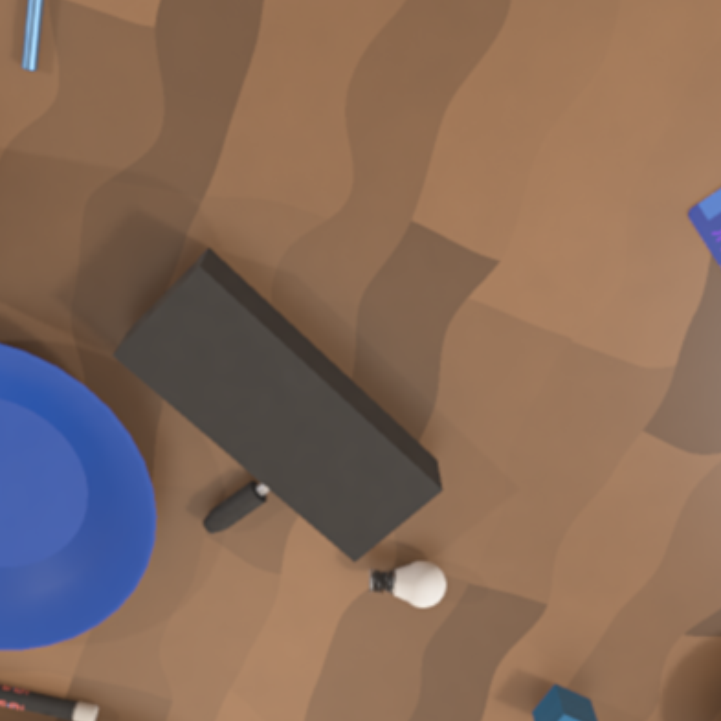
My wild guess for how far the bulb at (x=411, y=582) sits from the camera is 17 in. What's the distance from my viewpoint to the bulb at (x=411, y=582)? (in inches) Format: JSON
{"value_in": 17.1}
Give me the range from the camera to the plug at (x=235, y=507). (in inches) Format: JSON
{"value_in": 16.8}
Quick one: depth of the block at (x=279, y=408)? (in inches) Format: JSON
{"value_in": 15.3}
